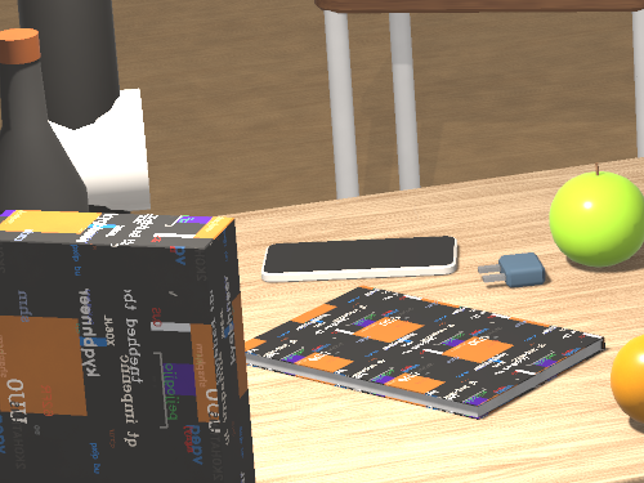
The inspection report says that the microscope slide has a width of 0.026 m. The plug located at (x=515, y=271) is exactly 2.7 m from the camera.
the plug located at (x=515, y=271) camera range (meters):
2.7
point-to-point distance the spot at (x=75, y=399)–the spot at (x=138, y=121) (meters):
0.4
